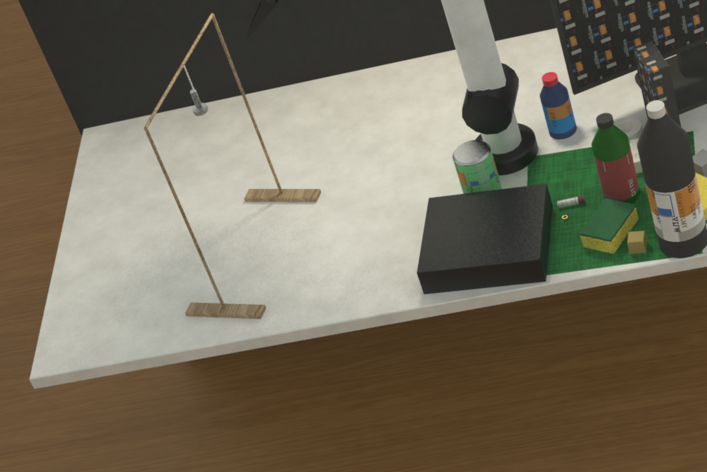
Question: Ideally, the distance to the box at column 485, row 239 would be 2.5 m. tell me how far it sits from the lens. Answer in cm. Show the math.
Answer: Physical size ≈ 23.6 cm
Opposite edges: (421, 245), (550, 232)
Apparent size = √((550 - 421)² + (245 - 232)²) = 130 px
Focal length ≈ 1850 px
Distance from the camera = focal length · physical size / apparent size = 1850 · 23.6 / 130 = 335.8 cm
